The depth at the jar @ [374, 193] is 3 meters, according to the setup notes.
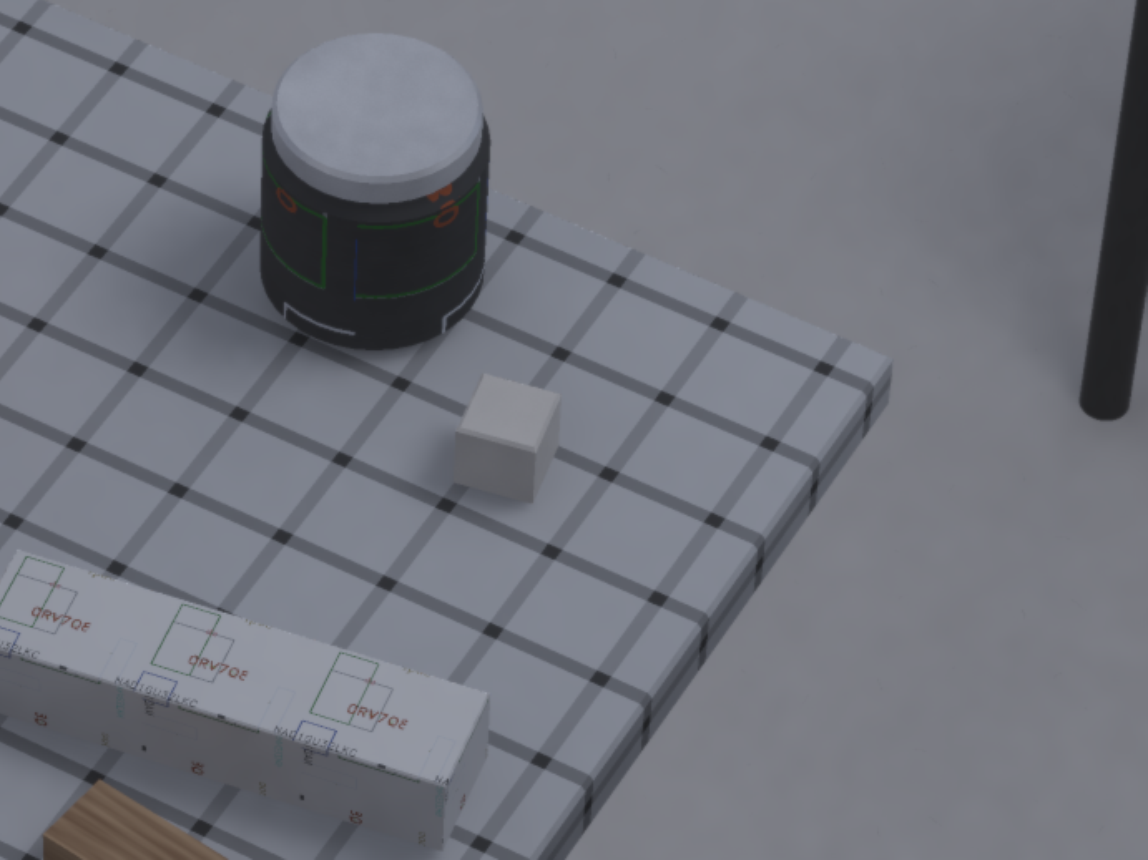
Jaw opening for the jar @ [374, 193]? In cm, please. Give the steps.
Depth = 300.0 cm (as stated)
Endpoints: (261, 189), (486, 193)
Span in the image = √((486 - 261)² + (193 - 189)²) = 225 px
Focal length ≈ 6980 px
Actual span = depth × span in the image / focal length = 300.0 × 225 / 6980 = 9.7 cm
